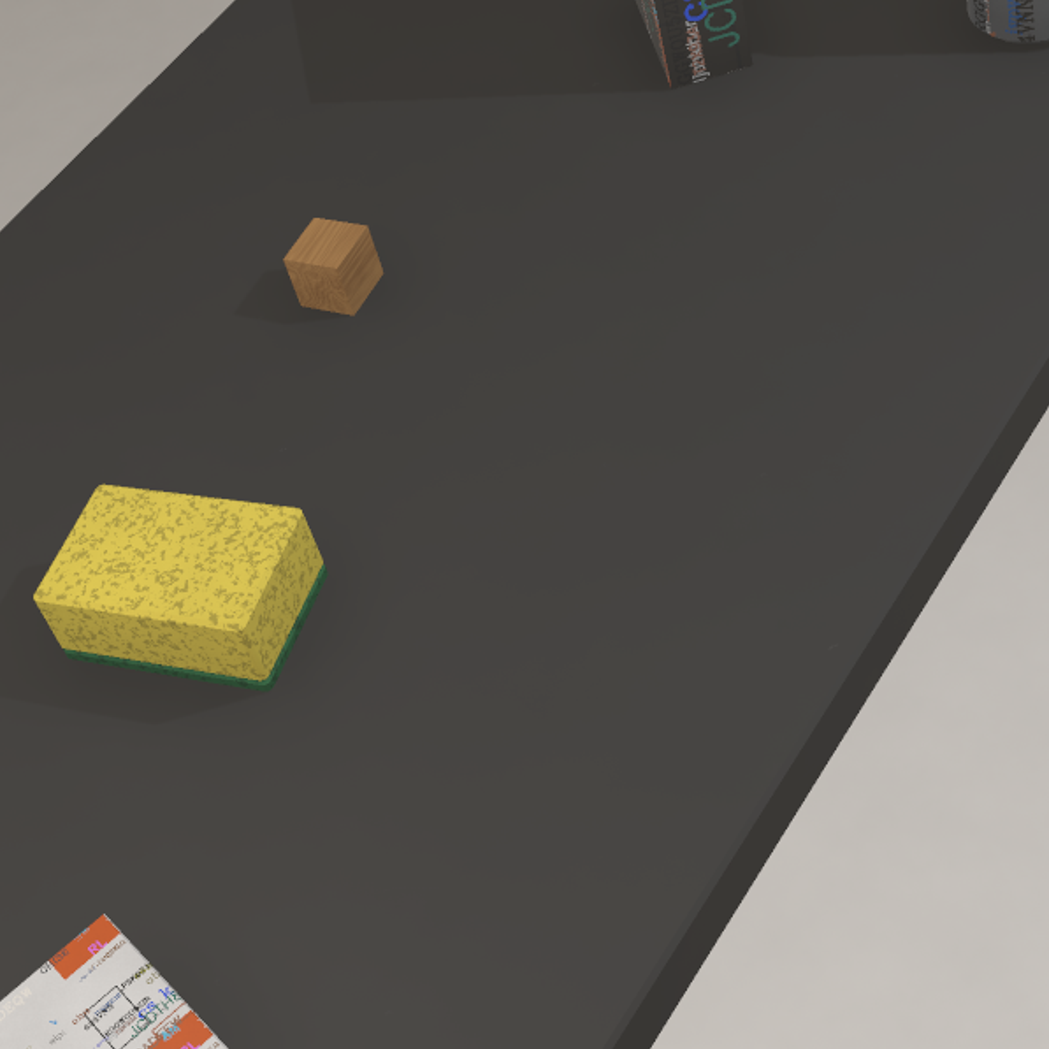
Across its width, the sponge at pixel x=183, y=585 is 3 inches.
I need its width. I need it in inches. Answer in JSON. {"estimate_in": 3}
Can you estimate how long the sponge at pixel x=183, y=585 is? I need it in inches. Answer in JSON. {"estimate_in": 4.4}
